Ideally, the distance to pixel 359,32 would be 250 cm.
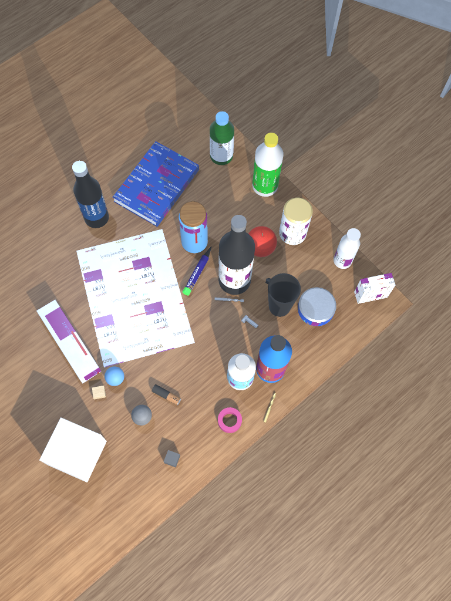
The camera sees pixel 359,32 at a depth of 282 cm.
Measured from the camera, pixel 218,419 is 152 cm away.
